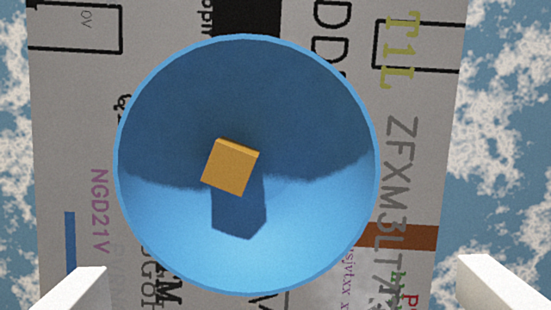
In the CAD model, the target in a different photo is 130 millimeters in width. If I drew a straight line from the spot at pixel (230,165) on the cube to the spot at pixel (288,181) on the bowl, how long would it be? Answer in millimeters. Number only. 53
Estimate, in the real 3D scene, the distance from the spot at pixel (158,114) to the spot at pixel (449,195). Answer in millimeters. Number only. 222
